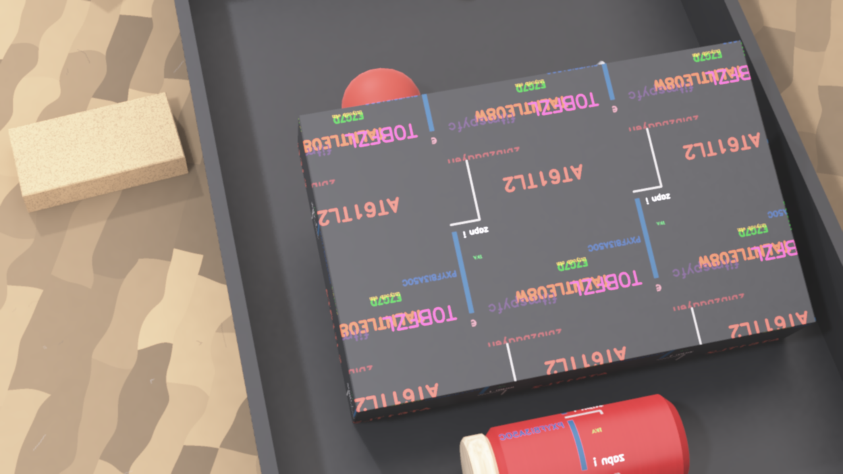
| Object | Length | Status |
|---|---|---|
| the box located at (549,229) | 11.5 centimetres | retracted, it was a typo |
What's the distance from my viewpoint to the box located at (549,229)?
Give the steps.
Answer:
Actual span ~ 30.3 cm
Edges: (322, 270), (778, 180)
Span in pixels = sqrt((778 - 322)**2 + (270 - 180)**2) = 465 px
Focal length ~ 1530 px
Distance = focal length * actual span / span in pixels = 1530 * 30.3 / 465 = 99.7 cm
